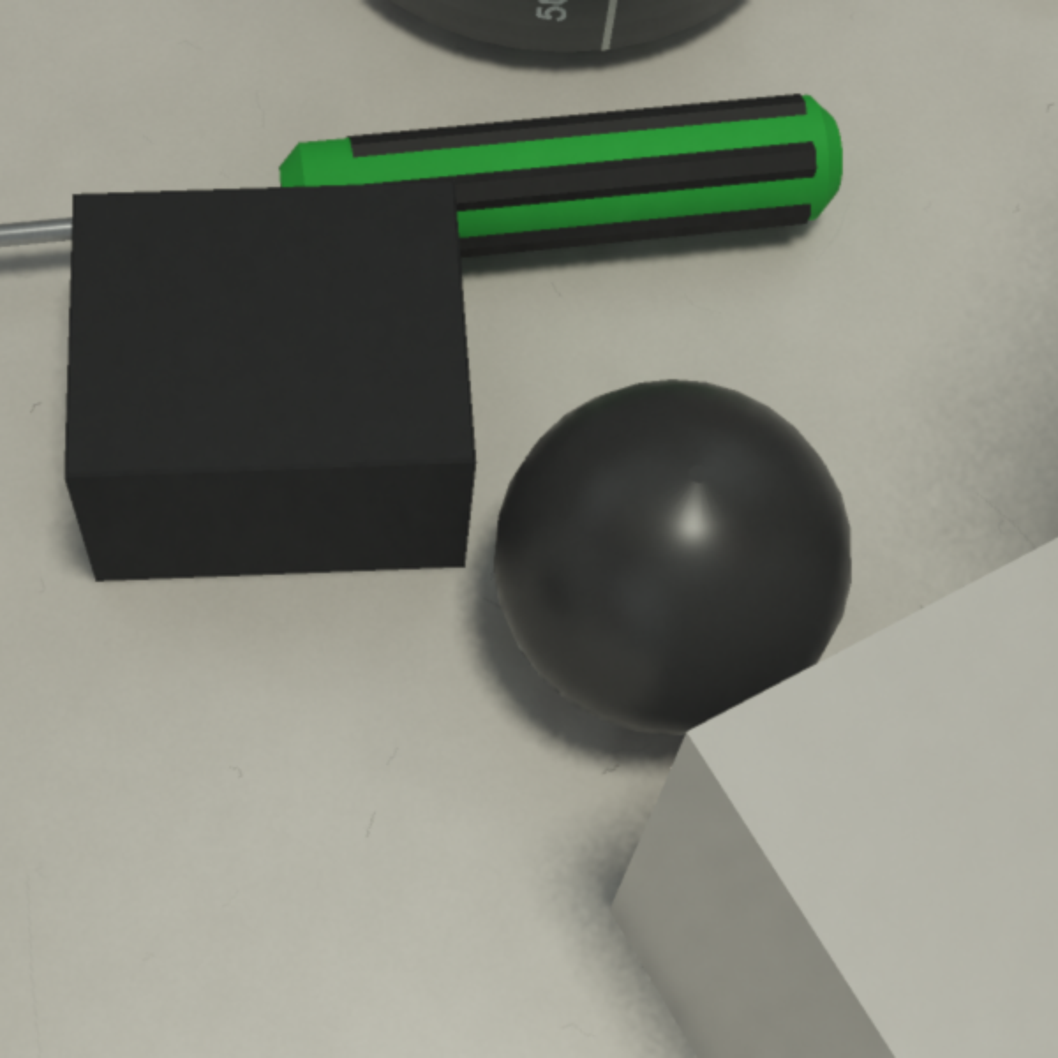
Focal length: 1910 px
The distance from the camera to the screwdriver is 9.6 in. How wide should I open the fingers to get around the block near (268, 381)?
about 1.8 in

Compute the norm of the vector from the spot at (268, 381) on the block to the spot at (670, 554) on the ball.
about 2 in

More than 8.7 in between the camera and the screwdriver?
yes

